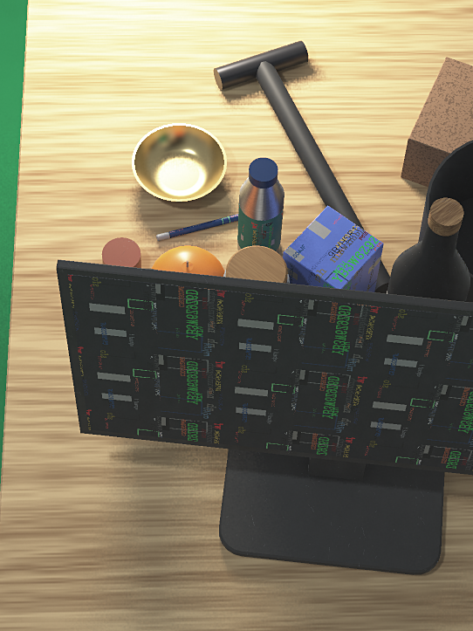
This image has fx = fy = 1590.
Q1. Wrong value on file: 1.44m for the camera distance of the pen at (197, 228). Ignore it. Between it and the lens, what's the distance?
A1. 1.75m.

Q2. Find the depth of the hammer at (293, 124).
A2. 1.8m.

